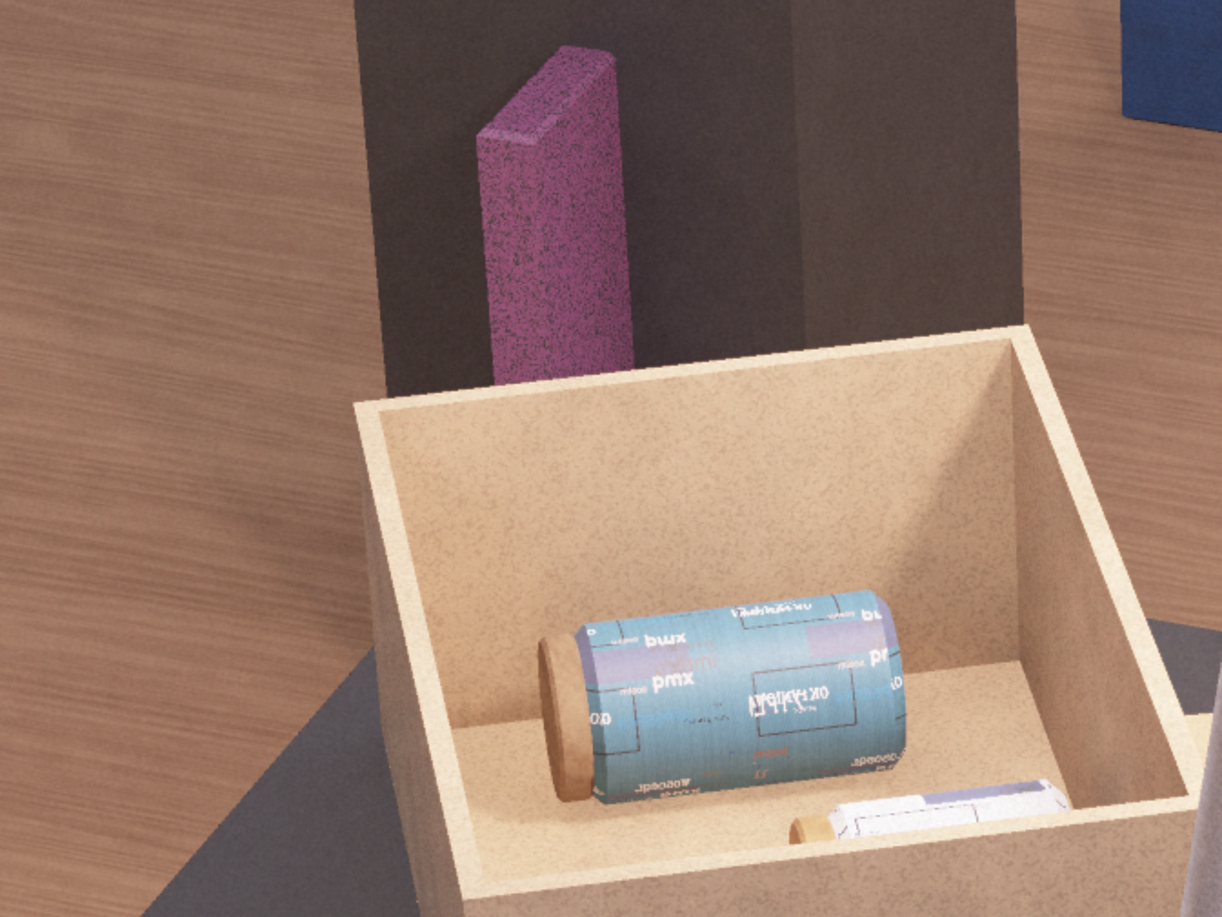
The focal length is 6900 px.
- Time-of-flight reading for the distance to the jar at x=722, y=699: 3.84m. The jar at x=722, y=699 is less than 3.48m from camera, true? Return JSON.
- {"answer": false}
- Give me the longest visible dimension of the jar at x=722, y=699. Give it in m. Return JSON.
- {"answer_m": 0.2}
